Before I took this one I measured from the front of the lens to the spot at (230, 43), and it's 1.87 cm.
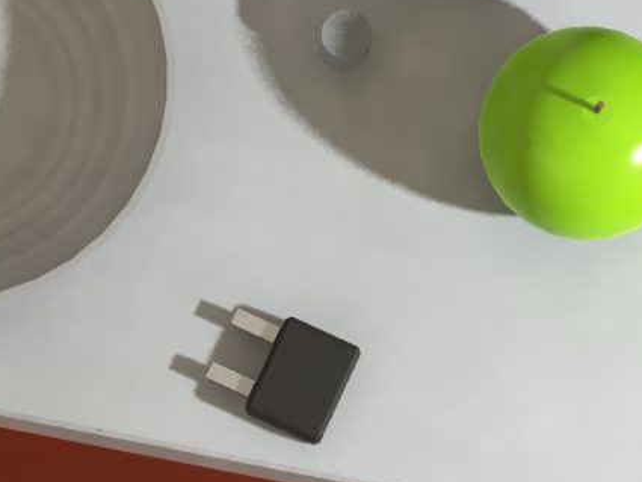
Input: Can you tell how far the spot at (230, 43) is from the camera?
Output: 1.87 cm can't be right. It looks like about 1.87 metres.
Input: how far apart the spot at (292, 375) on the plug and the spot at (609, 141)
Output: approx. 0.15 metres
